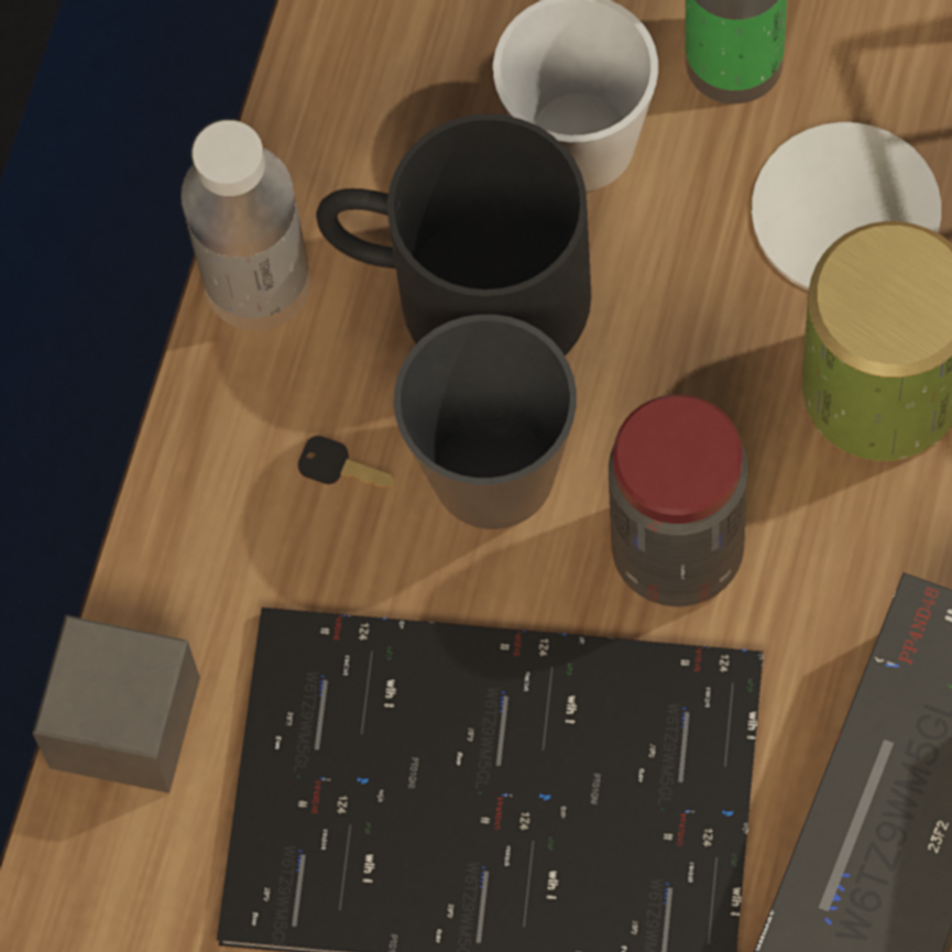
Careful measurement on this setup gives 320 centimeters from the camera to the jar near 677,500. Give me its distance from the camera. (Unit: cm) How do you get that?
Distance from the camera ≈ 320.0 cm (your figure)
No estimate is needed, so the answer is 320.0 cm.
